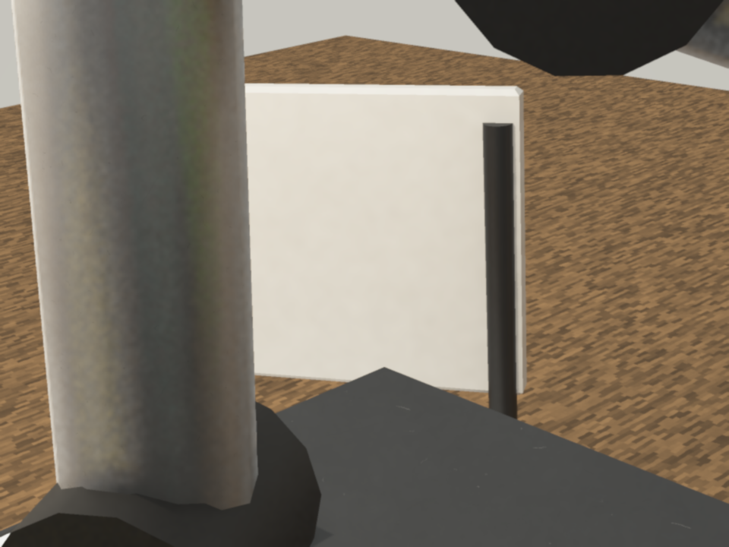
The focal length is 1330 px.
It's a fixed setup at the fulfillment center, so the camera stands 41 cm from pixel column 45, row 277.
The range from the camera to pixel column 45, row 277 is 41 cm.
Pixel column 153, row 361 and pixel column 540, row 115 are 438 cm apart.
